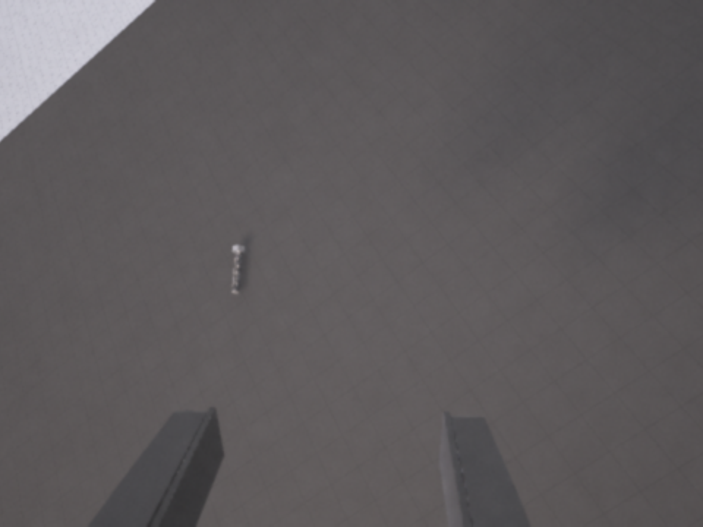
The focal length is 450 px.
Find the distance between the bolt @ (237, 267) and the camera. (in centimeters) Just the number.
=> 18.6
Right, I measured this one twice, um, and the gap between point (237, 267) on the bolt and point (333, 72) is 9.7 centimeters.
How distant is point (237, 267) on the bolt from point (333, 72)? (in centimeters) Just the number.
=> 9.7
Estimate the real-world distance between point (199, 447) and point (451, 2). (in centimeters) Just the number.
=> 19.1
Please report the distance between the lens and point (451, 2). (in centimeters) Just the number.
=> 18.7
